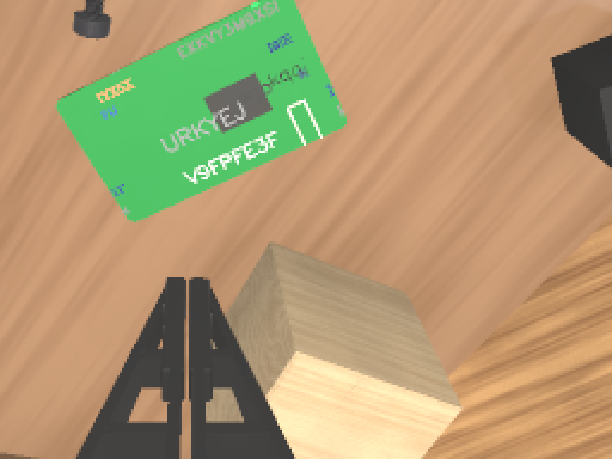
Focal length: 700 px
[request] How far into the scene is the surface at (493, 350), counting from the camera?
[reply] 0.319 metres.
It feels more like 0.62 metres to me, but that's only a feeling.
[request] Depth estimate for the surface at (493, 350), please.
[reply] 0.319 metres.
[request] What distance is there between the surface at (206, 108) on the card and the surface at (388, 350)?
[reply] 0.101 metres.
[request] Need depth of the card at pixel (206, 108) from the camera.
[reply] 0.233 metres.
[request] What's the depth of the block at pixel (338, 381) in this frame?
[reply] 0.225 metres.
